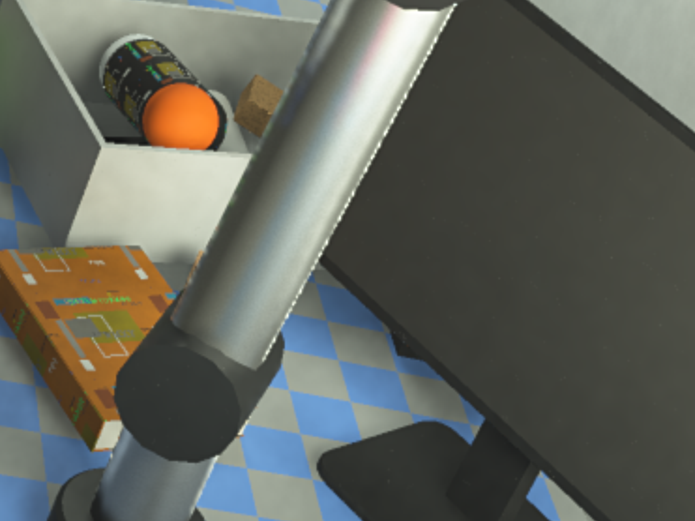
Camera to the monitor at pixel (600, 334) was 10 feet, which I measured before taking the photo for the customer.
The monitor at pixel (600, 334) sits 10 feet from the camera.
